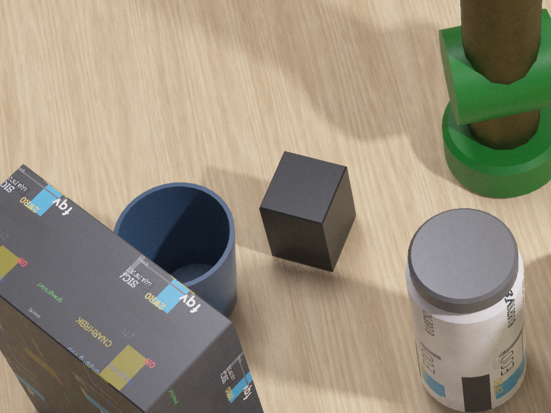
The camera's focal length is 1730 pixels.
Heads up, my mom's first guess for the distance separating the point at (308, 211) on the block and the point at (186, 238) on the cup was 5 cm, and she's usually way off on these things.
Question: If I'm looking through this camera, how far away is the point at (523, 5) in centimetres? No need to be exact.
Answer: That's 96 cm.

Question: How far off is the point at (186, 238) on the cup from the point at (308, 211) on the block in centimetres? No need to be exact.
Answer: That's roughly 9 cm.

